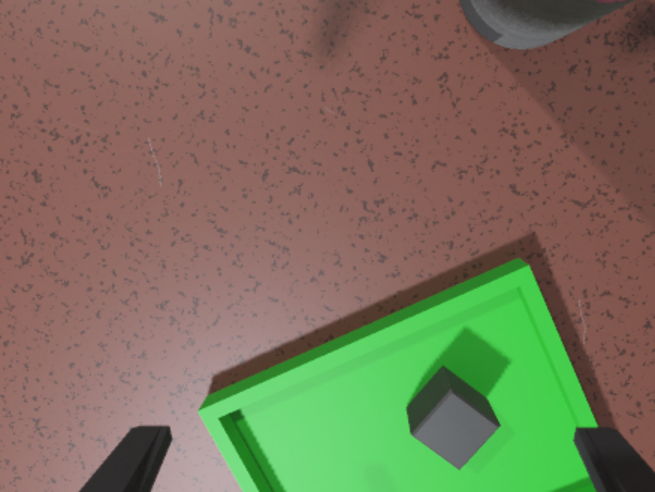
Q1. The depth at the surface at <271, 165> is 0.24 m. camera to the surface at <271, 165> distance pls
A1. 0.24 m

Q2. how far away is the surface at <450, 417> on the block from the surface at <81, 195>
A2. 0.185 m

